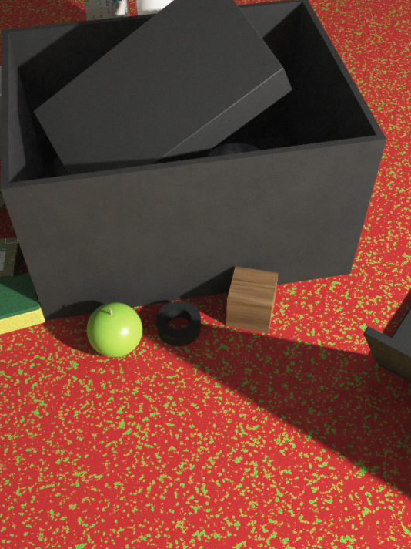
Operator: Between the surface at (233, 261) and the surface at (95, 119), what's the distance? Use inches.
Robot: 9.1 inches
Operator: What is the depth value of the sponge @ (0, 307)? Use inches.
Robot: 30.4 inches
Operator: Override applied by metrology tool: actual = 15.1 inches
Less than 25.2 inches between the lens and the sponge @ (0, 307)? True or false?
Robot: true
